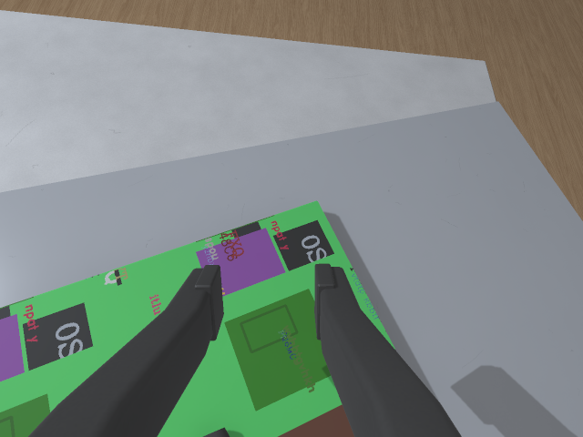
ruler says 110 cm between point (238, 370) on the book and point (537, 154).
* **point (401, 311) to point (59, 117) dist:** 20.5 cm
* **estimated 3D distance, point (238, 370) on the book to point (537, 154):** 110 cm
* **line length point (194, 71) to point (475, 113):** 17.5 cm
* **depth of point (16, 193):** 18.9 cm
